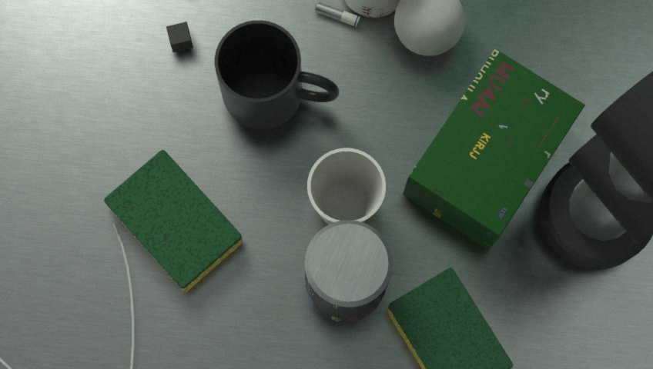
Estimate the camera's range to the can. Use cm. 98.4 cm
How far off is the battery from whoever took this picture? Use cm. 114.4 cm
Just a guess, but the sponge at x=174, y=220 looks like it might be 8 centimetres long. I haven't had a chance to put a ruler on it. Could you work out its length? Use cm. 11.5 cm
